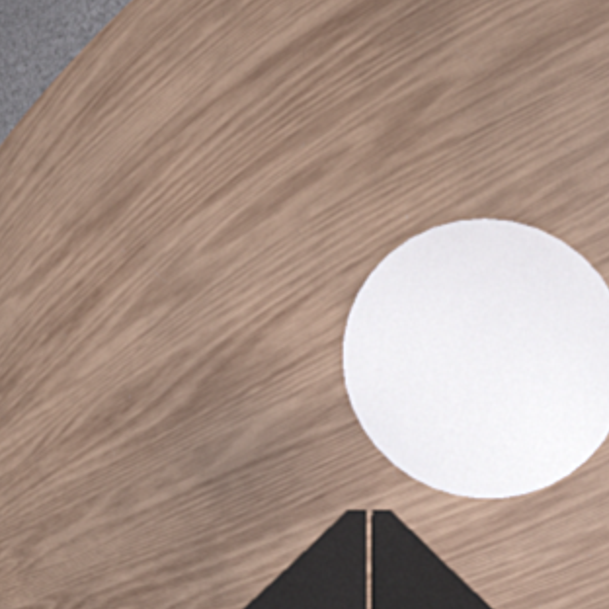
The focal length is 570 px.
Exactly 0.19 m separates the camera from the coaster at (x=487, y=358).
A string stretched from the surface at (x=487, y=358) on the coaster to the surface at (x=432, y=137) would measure 0.08 m.
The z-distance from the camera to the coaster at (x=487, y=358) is 0.19 m.
